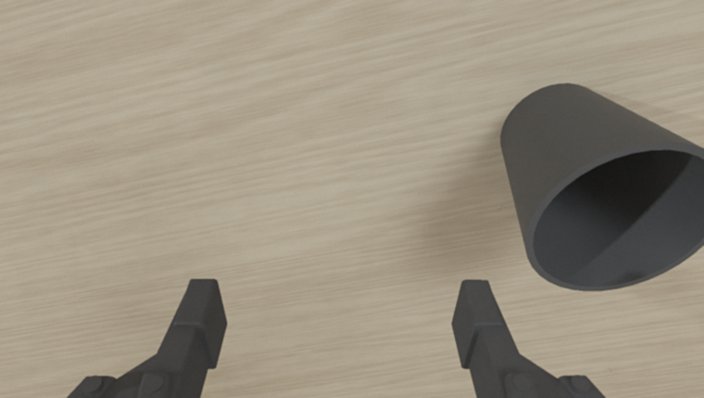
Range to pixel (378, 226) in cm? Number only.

26.7

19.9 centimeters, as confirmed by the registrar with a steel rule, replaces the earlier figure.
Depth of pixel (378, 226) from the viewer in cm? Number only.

19.9

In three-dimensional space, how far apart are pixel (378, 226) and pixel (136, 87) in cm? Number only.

11.1

